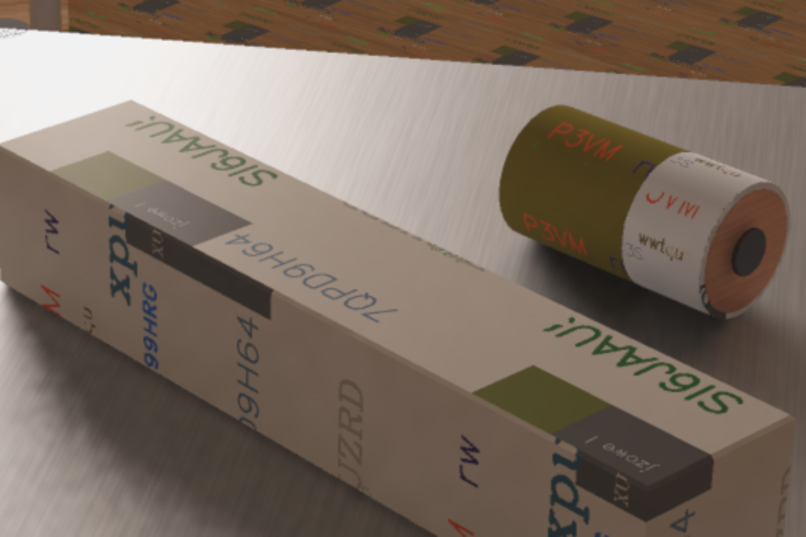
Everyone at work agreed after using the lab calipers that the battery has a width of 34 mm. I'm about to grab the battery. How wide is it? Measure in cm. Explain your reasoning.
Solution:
Actual size ≈ 3.4 cm (your figure)
So the width is 3.4 cm.
